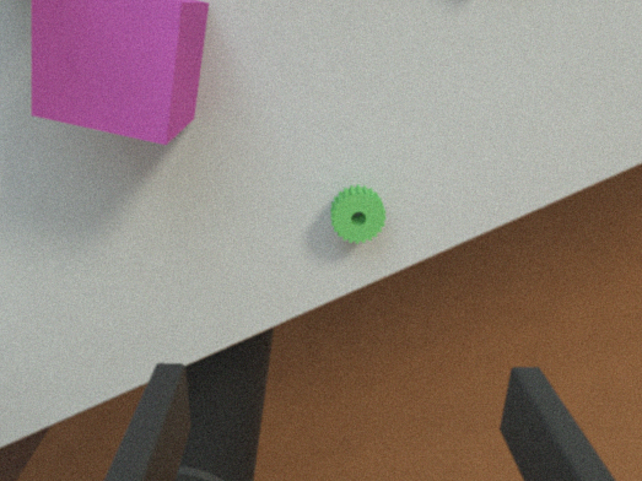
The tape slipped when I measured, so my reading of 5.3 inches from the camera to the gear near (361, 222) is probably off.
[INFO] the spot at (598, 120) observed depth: 10.3 inches
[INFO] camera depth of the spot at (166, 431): 4.1 inches
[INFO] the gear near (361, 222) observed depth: 10.7 inches
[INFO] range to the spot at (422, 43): 9.7 inches
